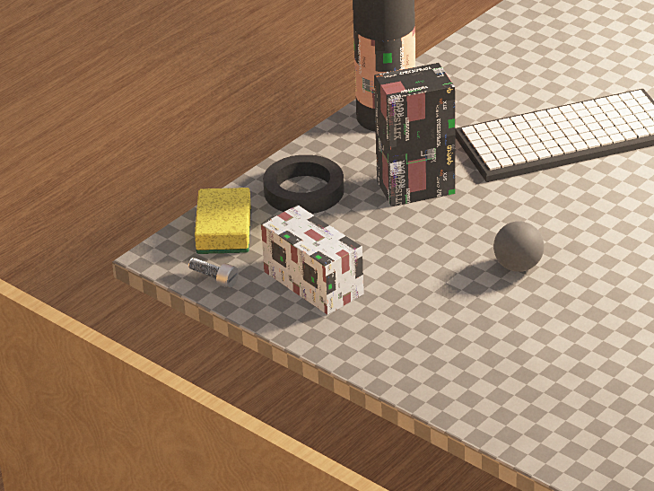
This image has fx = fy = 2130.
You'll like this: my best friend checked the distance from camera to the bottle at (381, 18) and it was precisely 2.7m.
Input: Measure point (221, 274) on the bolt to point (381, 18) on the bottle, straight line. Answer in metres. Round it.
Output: The straight-line distance between point (221, 274) on the bolt and point (381, 18) on the bottle is 0.4m.
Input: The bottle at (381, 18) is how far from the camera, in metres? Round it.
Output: The z-distance from the camera to the bottle at (381, 18) is 2.7m.
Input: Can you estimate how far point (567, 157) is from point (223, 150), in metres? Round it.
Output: Going straight from point (223, 150) to point (567, 157) covers 1.3m.
